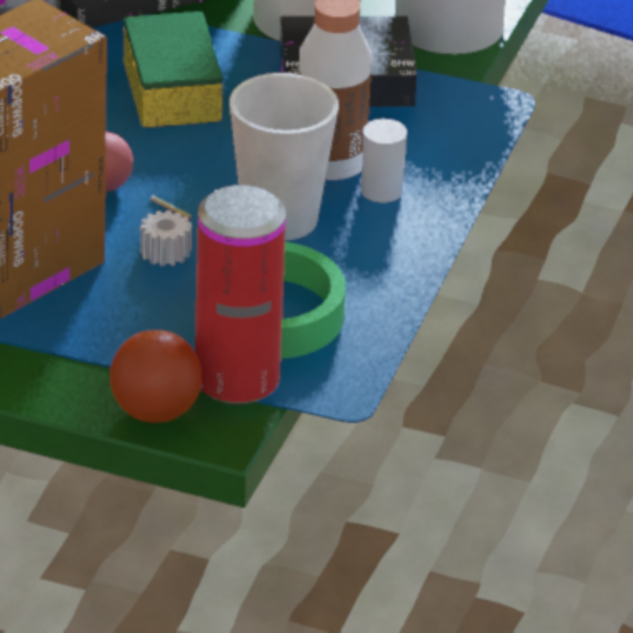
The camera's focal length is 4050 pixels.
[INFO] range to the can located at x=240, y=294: 2.45 m
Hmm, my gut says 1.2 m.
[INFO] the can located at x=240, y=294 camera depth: 2.45 m
